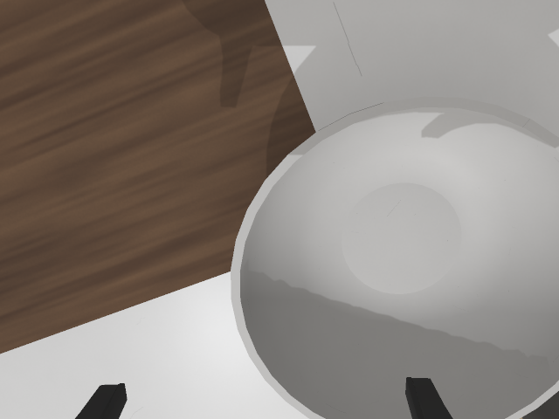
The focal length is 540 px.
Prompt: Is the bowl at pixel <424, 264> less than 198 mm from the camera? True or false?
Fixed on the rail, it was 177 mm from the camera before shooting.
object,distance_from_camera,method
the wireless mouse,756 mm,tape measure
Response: True

